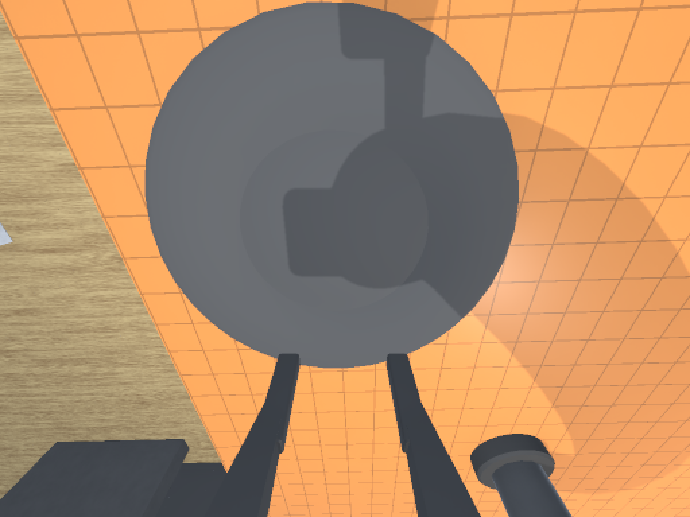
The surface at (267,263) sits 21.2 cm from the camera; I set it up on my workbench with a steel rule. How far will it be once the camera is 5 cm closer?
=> 16.2 cm
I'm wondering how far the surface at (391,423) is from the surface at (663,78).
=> 41 cm
